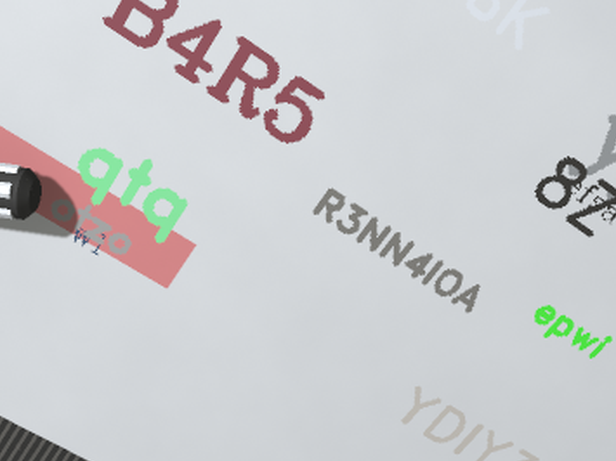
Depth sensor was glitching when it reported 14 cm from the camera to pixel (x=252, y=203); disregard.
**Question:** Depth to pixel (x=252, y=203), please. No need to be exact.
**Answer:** 25 cm

